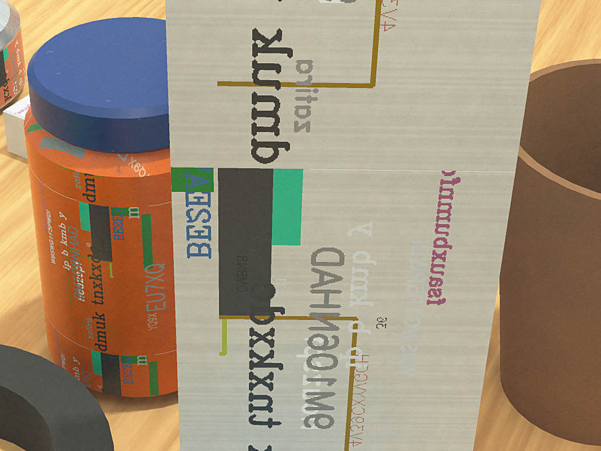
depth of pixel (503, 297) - 420 mm.
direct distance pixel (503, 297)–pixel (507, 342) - 16 mm.
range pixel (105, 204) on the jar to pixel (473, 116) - 152 mm.
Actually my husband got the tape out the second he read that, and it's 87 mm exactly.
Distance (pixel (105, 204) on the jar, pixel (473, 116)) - 87 mm.
